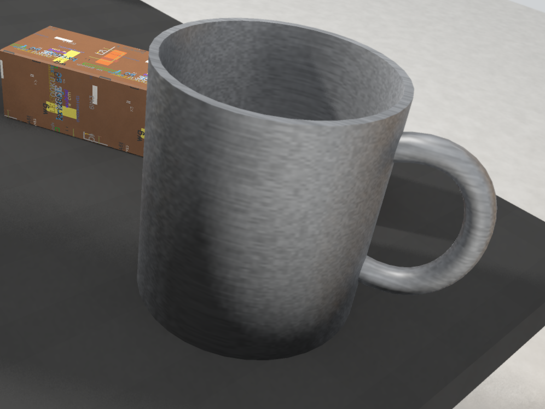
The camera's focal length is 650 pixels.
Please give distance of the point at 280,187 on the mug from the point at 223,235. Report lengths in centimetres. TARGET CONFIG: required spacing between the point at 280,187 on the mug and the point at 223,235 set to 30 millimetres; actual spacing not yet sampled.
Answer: 2.5 centimeters
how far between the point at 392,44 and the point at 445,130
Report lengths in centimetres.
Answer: 95.3 centimeters
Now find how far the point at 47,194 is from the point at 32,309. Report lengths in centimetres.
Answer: 7.2 centimeters
